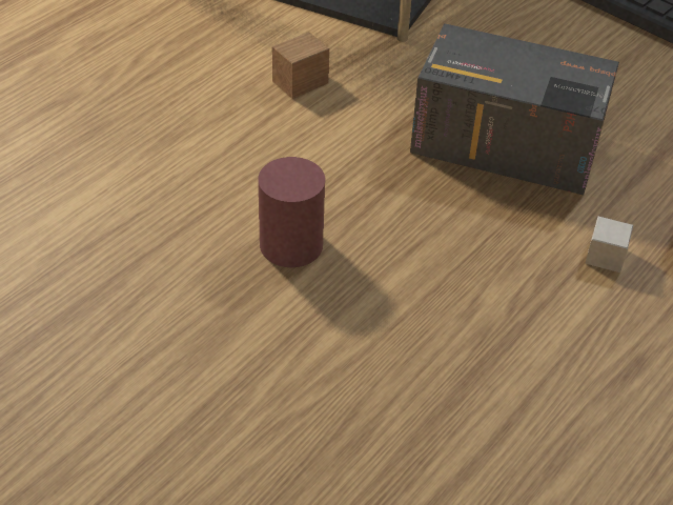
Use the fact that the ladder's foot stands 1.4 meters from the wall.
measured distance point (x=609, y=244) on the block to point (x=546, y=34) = 0.269 meters
